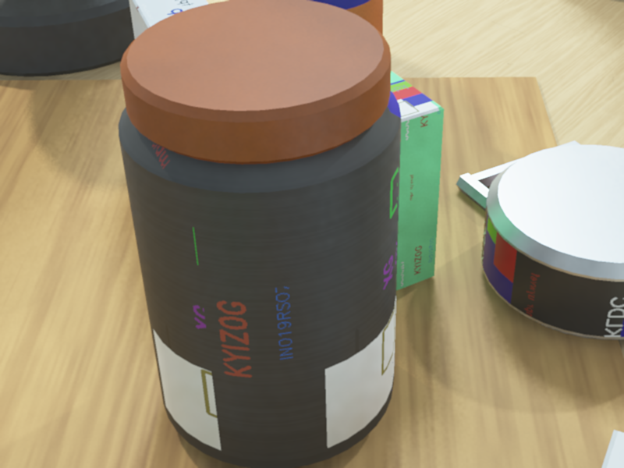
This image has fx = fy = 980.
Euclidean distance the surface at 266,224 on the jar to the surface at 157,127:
3.6 cm
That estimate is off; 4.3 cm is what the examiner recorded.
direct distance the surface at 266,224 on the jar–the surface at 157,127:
4.3 cm
